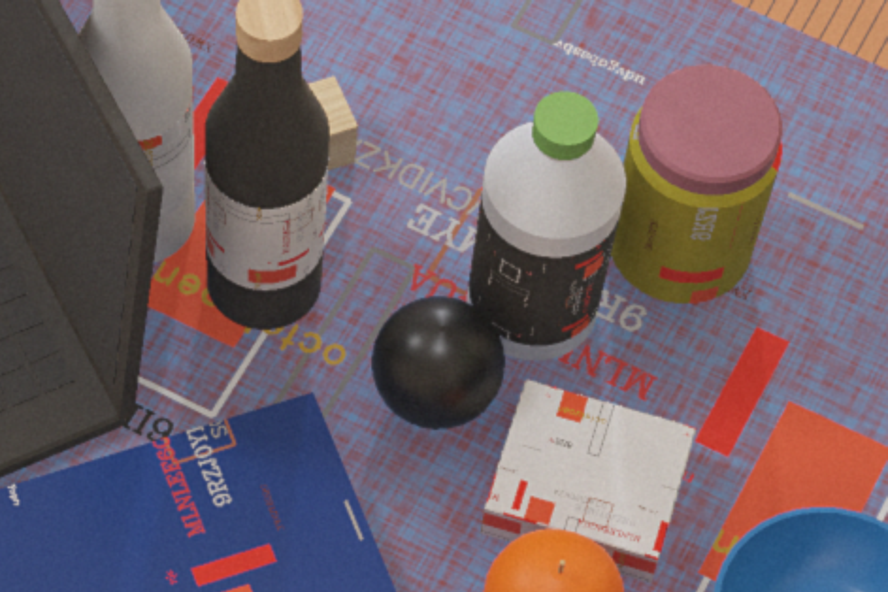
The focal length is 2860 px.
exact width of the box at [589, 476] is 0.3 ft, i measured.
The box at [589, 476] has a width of 0.3 ft.
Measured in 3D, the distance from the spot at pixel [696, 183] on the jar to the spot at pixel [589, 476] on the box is 0.5 ft.
